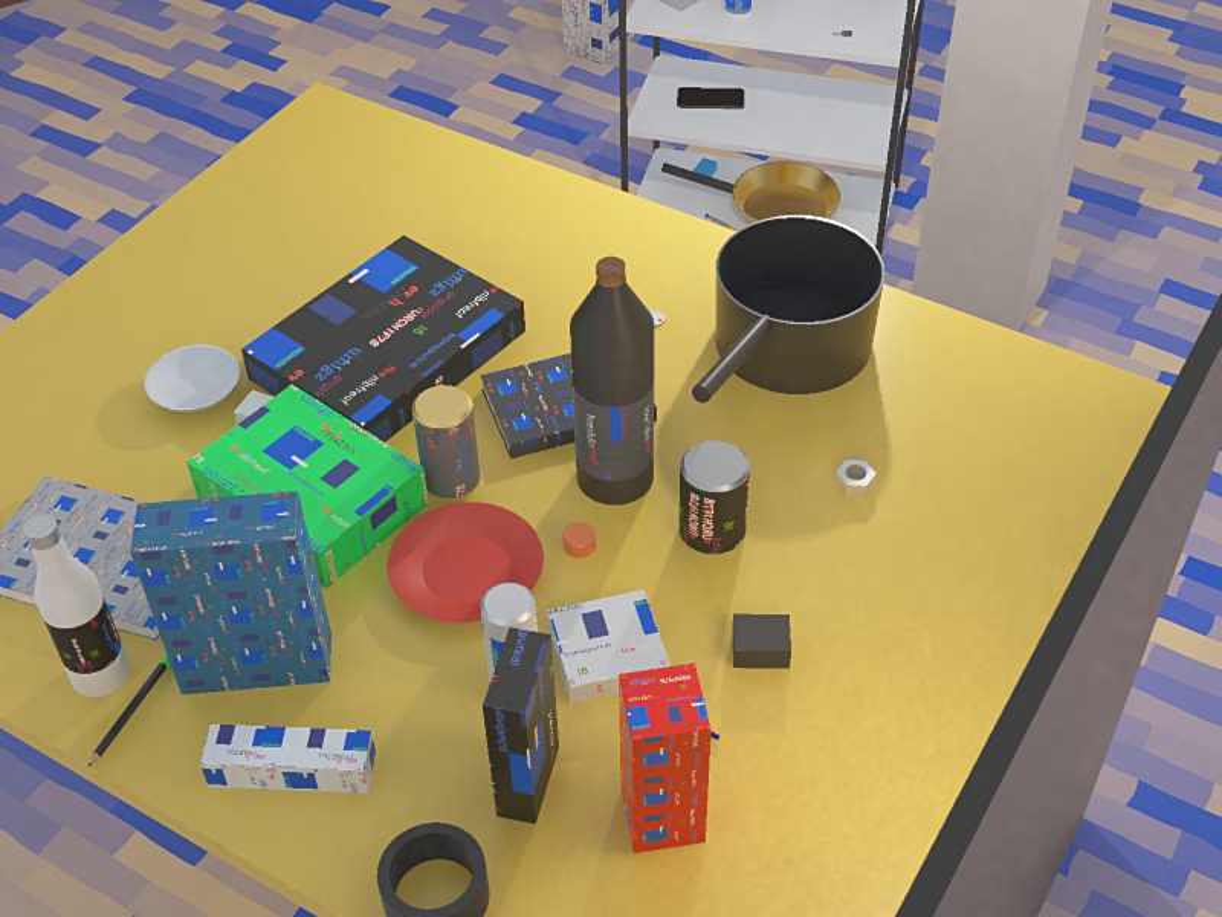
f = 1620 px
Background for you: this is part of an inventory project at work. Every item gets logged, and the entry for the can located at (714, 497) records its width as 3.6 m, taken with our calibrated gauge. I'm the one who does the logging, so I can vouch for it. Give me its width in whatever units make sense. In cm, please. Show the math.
3.6 m can't be right, so I'll go by the picture.
Distance ≈ 171.0 cm
Opposite edges: (681, 496), (748, 498)
Size in pixels = √((748 − 681)² + (498 − 496)²) = 67 px
Physical size = distance × size in pixels / focal length = 171.0 × 67 / 1620 = 7.1 cm
